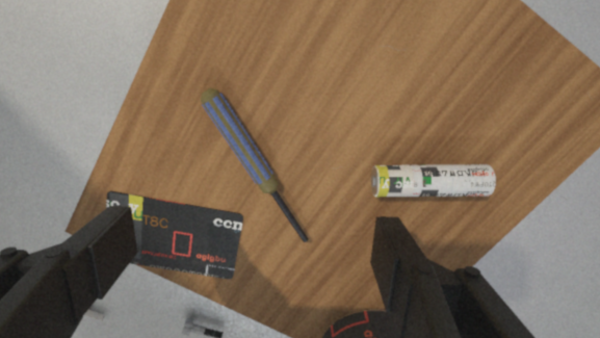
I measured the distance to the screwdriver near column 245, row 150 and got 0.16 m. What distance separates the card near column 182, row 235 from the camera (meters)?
0.188 m from the camera.
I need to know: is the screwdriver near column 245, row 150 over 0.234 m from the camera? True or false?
false
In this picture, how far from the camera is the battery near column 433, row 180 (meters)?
It's 0.163 m away.
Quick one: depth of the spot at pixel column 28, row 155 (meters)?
The camera is 0.168 m from the spot at pixel column 28, row 155.
